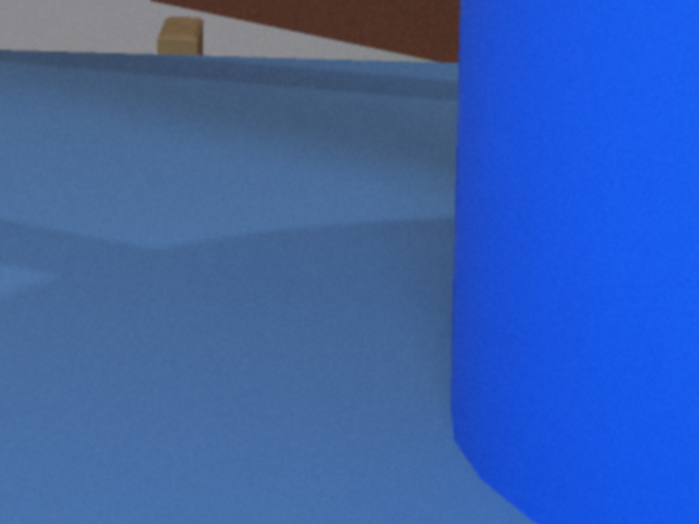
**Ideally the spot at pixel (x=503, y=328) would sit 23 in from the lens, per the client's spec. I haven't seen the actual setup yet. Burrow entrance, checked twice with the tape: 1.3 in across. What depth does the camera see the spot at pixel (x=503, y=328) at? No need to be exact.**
Close to 13 in.

